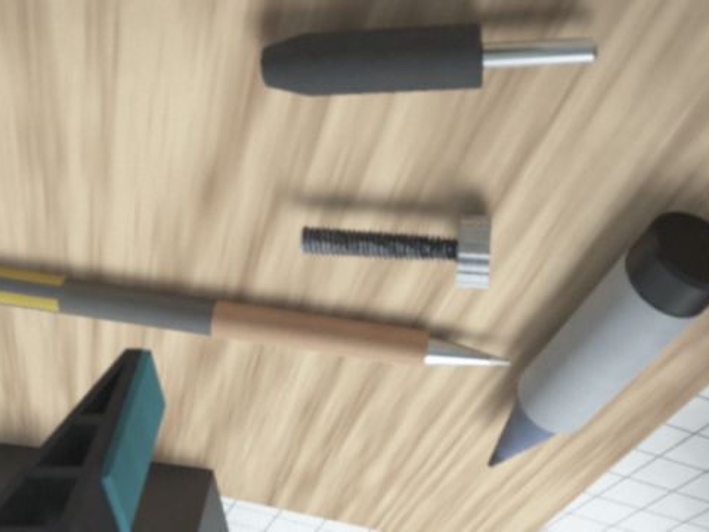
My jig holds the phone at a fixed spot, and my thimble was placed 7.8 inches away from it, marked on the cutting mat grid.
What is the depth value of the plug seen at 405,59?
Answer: About 5.4 inches.
